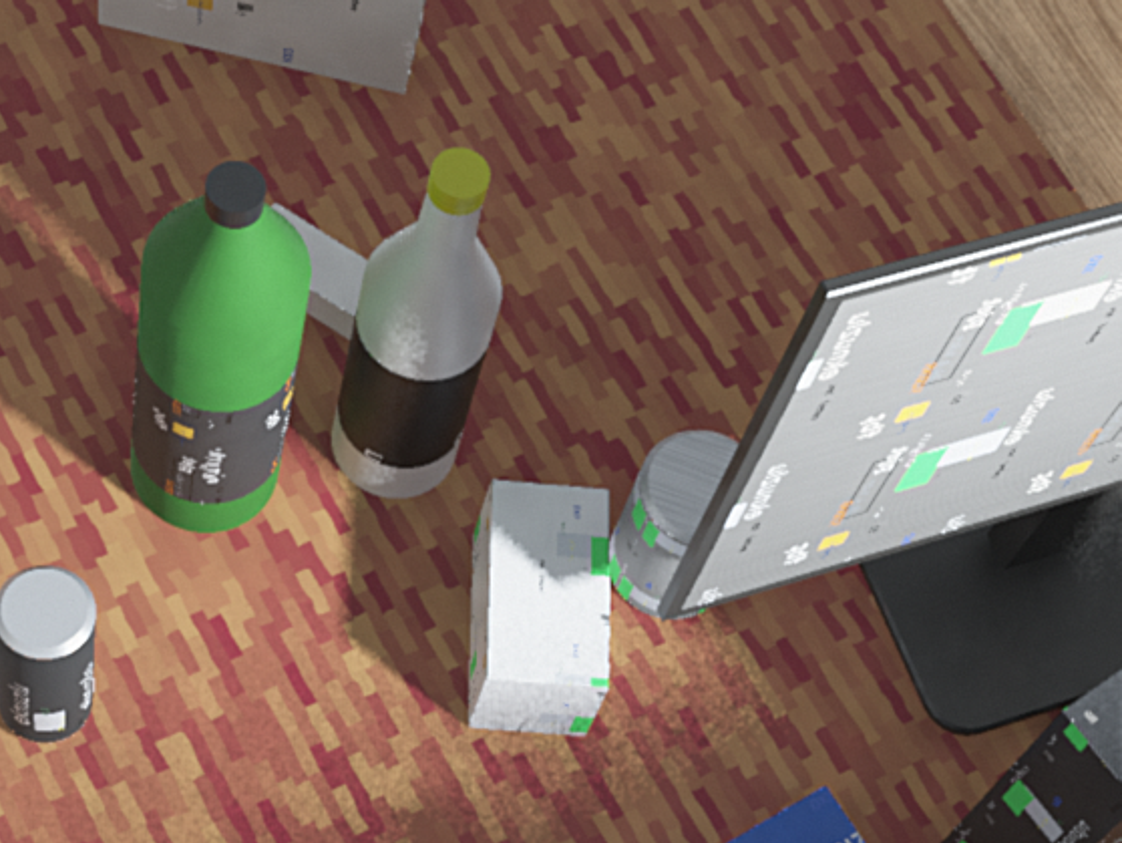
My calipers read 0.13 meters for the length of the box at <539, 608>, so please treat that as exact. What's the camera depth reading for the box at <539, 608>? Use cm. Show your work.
True size ≈ 13.0 cm (from the question)
Edges: (537, 732), (544, 486)
Size in pixels = √((544 − 537)² + (732 − 486)²) = 246 px
Focal length ≈ 2690 px
Distance from the camera = focal length × true size / size in pixels = 2690 × 13.0 / 246 = 142.2 cm
